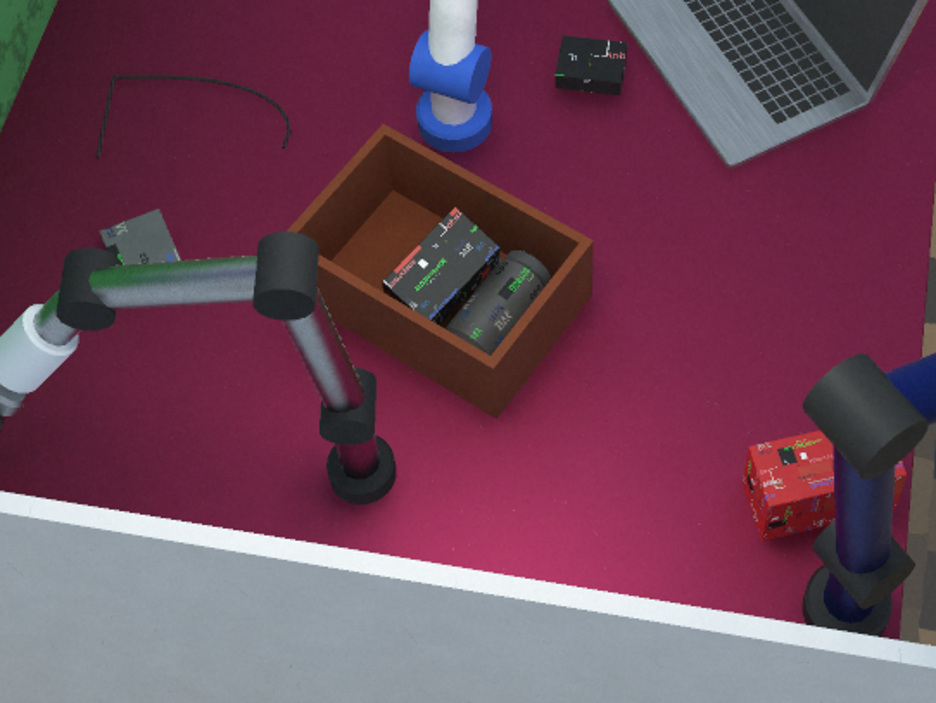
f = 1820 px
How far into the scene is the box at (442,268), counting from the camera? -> around 2.05 m
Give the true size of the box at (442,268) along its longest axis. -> around 0.12 m
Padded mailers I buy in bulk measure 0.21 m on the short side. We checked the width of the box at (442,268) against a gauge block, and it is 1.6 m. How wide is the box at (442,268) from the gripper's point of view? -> It looks closer to 0.08 m, so I'd double-check that 1.6 m.
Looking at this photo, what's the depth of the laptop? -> around 2.41 m
